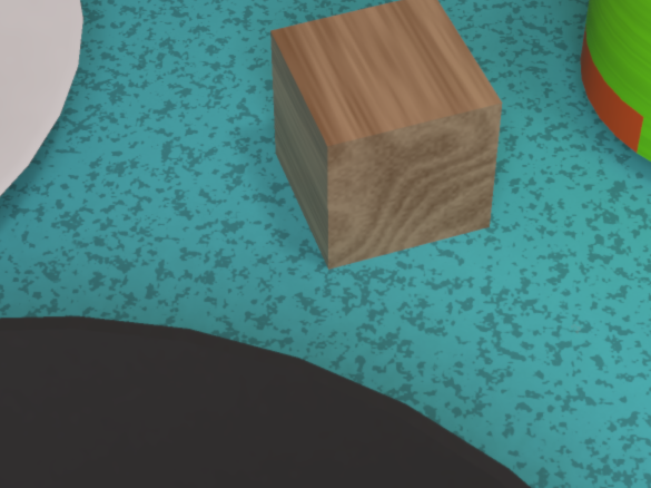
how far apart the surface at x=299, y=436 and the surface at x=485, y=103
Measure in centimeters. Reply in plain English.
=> Going straight from the surface at x=299, y=436 to the surface at x=485, y=103 covers 9 cm.
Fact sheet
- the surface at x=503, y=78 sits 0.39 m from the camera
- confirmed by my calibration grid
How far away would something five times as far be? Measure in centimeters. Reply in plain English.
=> That would be 195 cm.
